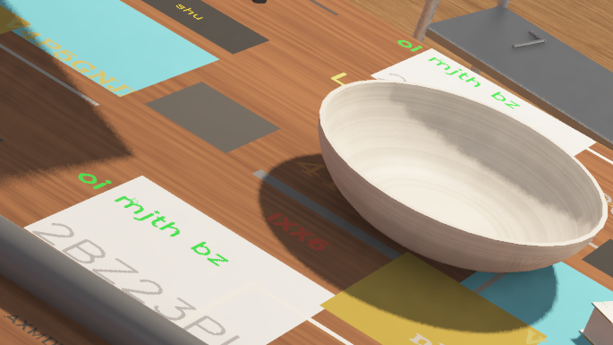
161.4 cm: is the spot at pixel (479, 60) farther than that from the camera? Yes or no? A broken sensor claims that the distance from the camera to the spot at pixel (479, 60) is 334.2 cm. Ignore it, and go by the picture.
Yes
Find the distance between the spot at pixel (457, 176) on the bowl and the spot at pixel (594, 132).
~105.2 cm
